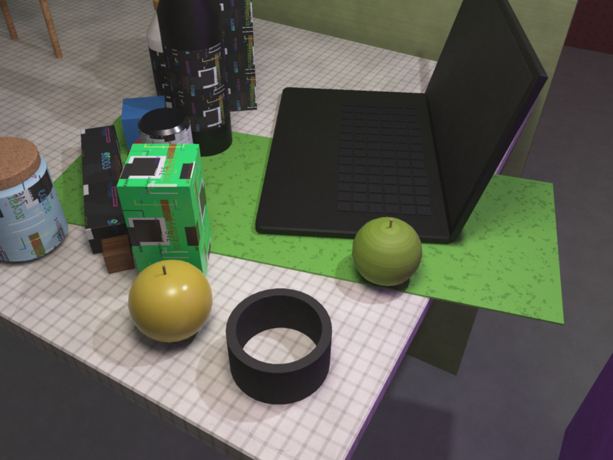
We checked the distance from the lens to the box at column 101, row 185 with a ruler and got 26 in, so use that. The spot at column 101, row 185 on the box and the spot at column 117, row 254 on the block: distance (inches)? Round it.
4
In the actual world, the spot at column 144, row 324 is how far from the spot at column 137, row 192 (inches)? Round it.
5
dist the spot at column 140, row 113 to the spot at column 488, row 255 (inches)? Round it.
18
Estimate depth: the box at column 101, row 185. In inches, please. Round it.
26
